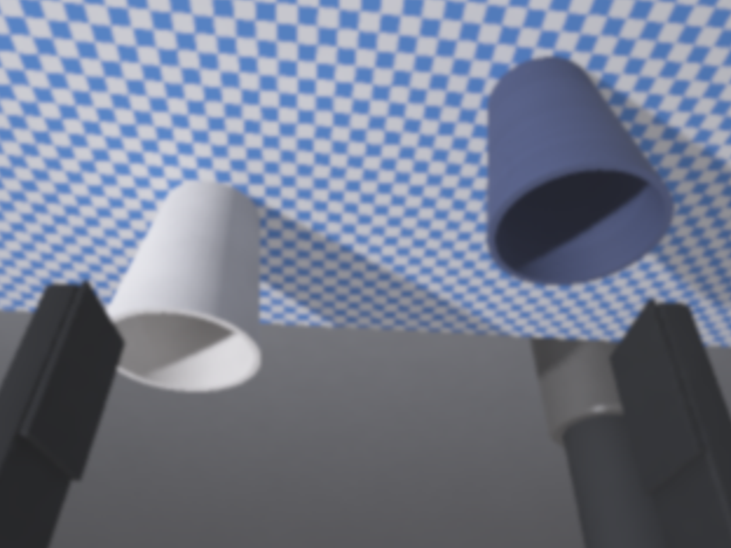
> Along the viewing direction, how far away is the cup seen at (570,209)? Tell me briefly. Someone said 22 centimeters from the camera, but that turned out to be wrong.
It's about 25.4 centimeters away.
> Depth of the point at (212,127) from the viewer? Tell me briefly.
That's 27.7 centimeters.
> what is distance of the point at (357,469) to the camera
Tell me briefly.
About 241.2 centimeters from the camera.
